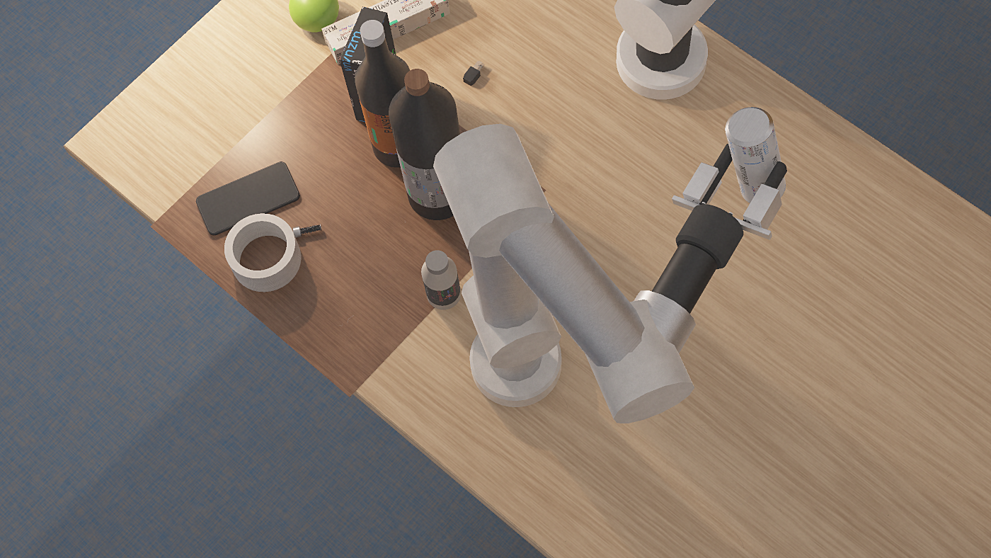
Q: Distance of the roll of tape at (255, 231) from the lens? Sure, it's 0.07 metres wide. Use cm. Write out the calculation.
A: Real size ≈ 7.0 cm (as stated)
Edges: (231, 268), (295, 236)
Apparent size = sqrt((295 - 231)^2 + (268 - 236)^2) = 72 px
Focal length ≈ 1430 px
Depth = focal length * real size / apparent size = 1430 * 7.0 / 72 = 139.0 cm
